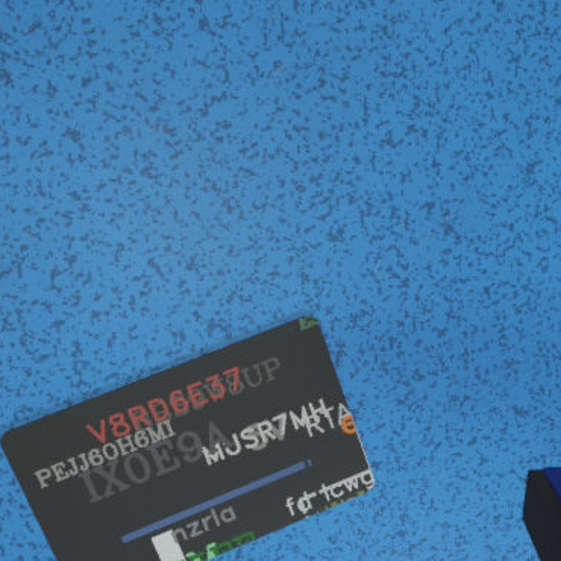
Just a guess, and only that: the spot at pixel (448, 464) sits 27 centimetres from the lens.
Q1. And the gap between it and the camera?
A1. About 20.2 centimetres

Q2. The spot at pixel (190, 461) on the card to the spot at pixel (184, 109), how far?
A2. About 9 centimetres

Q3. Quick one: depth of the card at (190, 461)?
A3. About 19 centimetres

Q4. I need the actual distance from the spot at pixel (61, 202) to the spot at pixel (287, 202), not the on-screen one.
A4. About 5.5 centimetres

